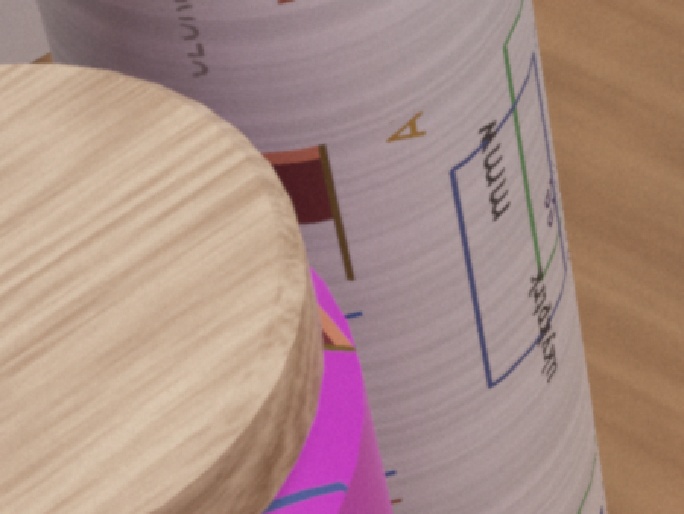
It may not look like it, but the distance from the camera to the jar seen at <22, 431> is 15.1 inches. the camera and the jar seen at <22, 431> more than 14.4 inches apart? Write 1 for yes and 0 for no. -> 1
